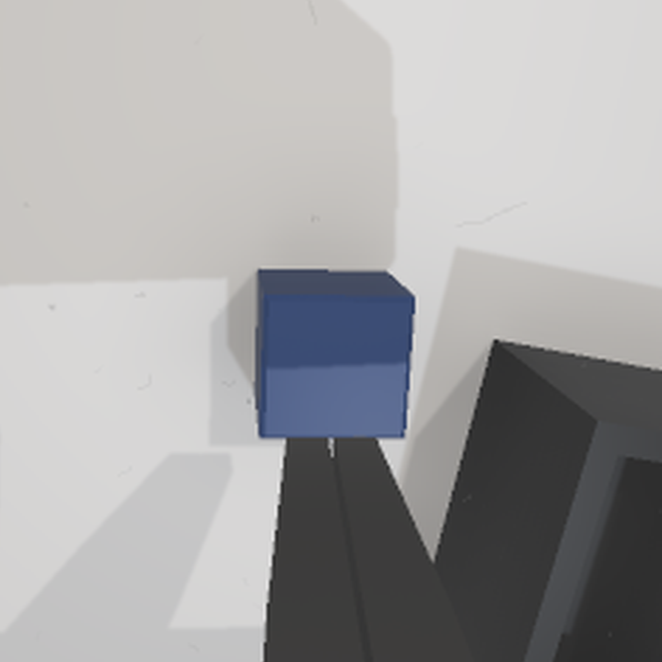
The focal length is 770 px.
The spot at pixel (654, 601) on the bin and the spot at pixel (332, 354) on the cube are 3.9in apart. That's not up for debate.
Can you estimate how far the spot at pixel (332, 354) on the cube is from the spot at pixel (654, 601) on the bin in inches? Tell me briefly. From what you told me, 3.9in.
